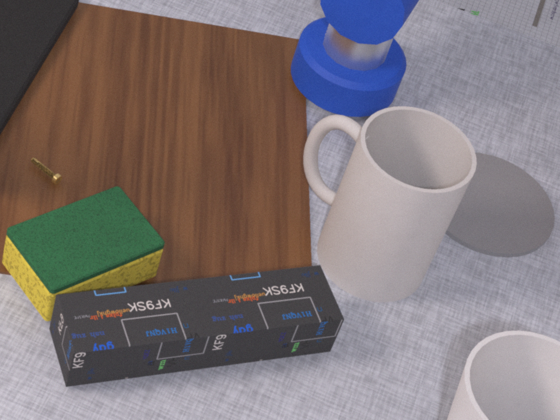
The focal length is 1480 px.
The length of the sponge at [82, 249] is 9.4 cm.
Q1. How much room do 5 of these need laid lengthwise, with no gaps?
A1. 47 cm

